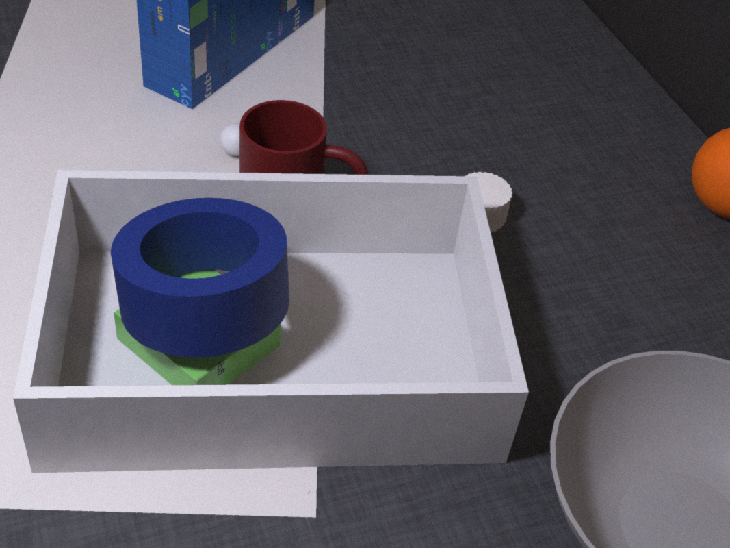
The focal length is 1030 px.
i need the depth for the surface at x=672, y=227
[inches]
33.7
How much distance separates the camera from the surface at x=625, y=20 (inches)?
48.1
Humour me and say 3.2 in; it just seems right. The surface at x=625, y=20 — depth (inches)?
48.1
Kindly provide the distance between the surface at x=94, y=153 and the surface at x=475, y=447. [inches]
16.2
